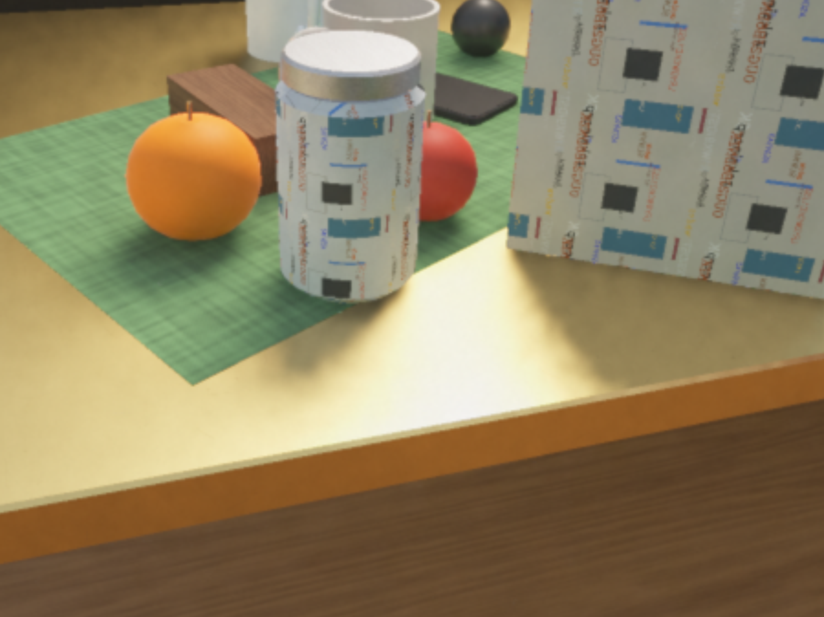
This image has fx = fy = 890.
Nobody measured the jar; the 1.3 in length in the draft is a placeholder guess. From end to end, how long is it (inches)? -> About 5.2 in
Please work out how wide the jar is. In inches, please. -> About 2.7 in
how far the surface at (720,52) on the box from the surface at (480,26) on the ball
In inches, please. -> About 14.5 in
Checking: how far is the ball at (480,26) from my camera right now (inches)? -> About 30.5 in
